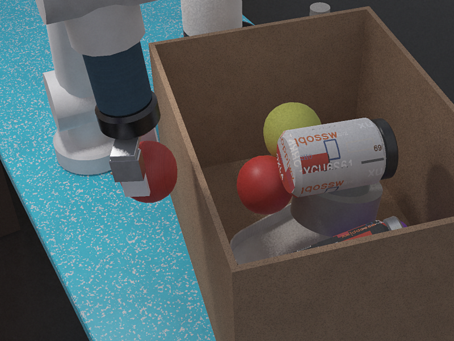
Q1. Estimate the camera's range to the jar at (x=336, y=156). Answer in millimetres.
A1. 804

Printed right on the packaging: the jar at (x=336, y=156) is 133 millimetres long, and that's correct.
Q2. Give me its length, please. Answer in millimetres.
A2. 133

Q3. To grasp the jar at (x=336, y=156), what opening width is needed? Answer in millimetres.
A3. 74

